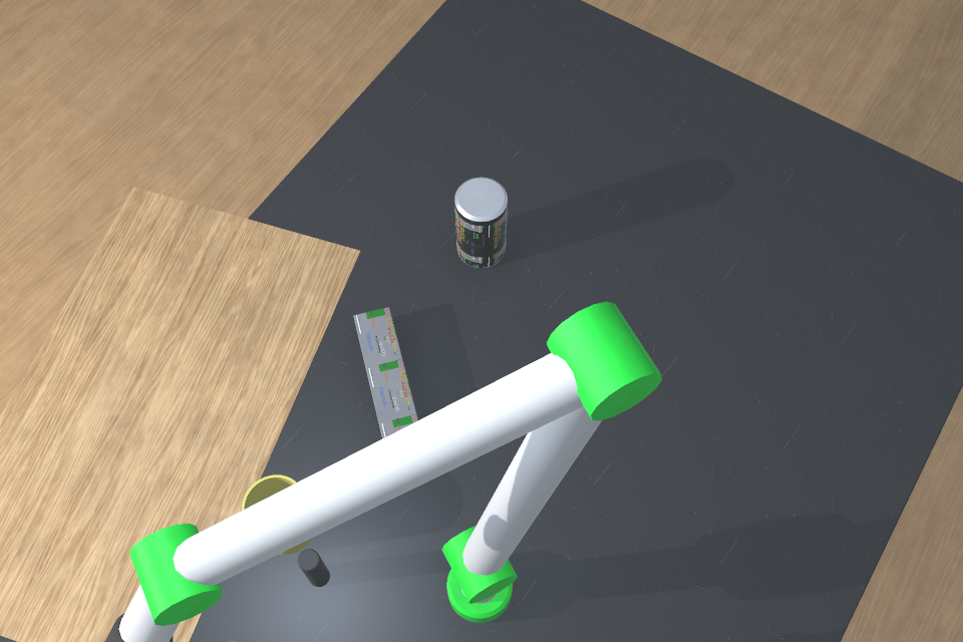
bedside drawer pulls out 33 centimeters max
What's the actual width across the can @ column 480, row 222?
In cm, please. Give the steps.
Depth ≈ 123.4 cm
Opposite edges: (455, 222), (506, 222)
Apparent span = 506 − 455 = 51 px
Focal length ≈ 990 px
Physical span = depth × apparent span ÷ focal length = 123.4 × 51 ÷ 990 = 6.4 cm
